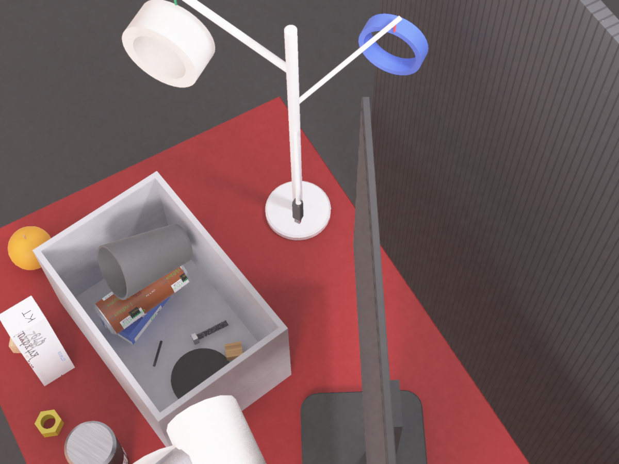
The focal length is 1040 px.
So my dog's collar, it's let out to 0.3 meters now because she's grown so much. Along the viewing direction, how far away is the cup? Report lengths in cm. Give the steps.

True size: about 6.7 cm
Endpoints: (133, 236), (158, 279)
Size in the image = sqrt((158 - 133)^2 + (279 - 236)^2) = 50 px
Depth = focal length * true size / size in the image = 1040 * 6.7 / 50 = 139.4 cm
